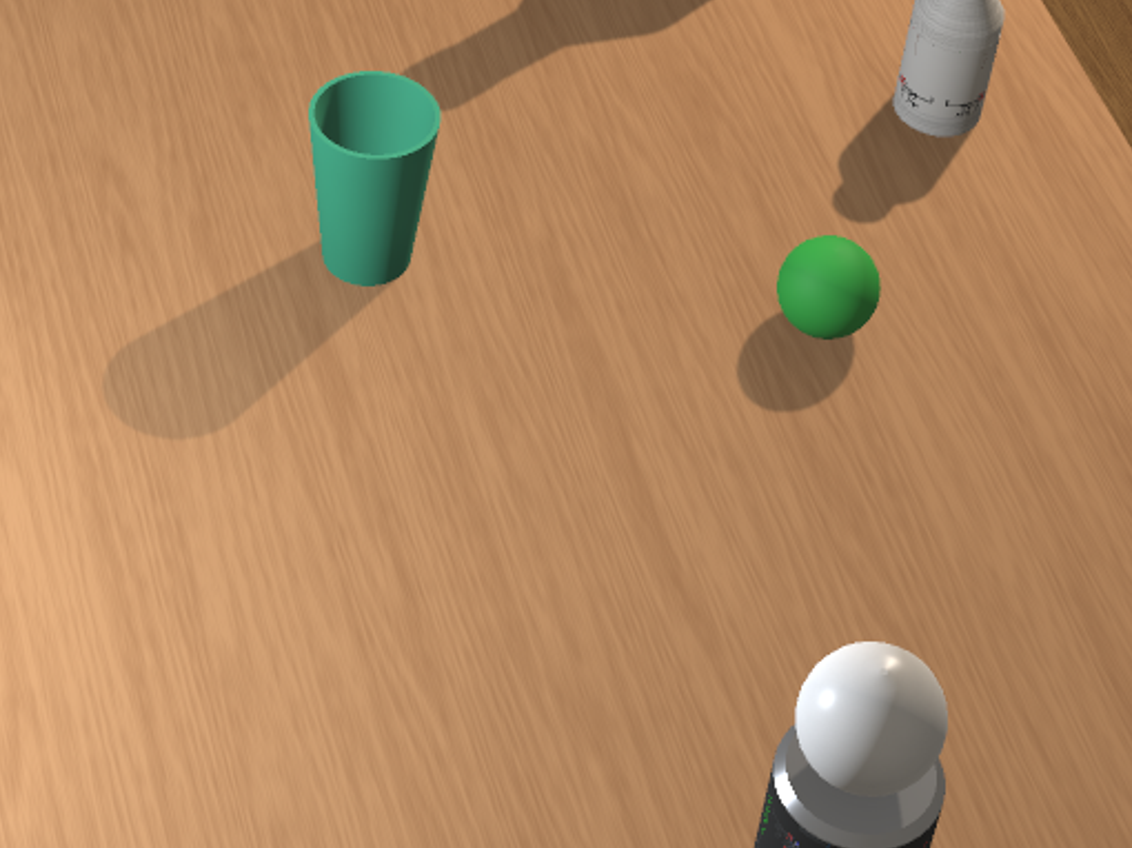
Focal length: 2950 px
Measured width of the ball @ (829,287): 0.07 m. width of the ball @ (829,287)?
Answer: 0.07 m
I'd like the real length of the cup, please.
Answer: 0.15 m
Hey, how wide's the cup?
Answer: 0.07 m
